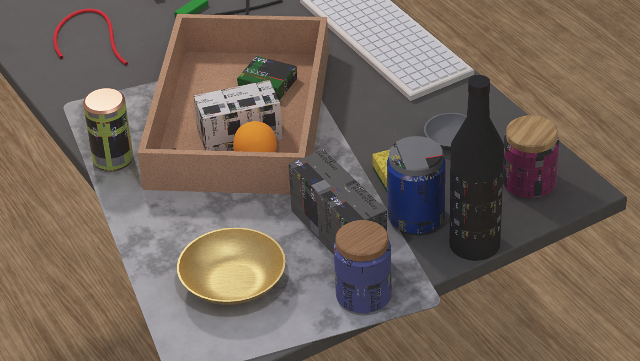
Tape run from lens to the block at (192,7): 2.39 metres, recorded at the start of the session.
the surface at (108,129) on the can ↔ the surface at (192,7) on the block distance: 0.38 metres
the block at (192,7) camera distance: 2.39 metres
